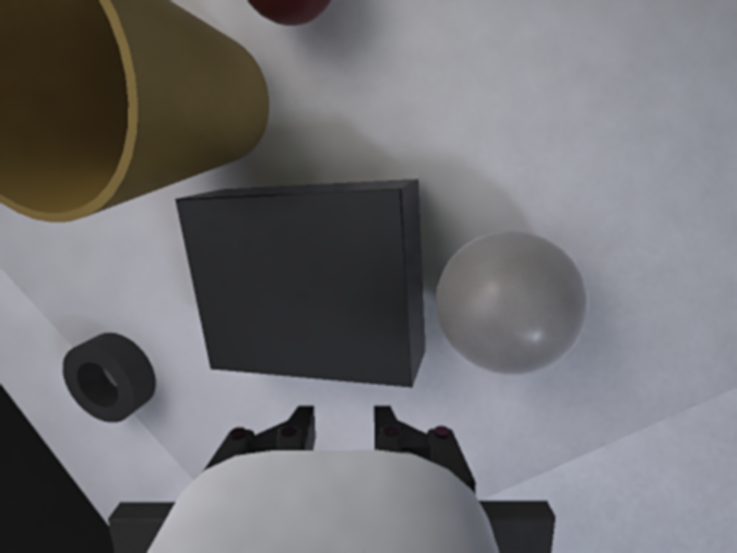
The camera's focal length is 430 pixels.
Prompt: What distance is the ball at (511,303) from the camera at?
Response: 0.145m.

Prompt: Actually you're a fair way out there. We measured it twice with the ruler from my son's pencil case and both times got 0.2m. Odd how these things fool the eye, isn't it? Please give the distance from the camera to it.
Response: 0.2m.

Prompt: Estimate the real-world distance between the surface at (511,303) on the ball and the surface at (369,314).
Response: 0.084m.

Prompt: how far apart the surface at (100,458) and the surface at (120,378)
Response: 0.154m.

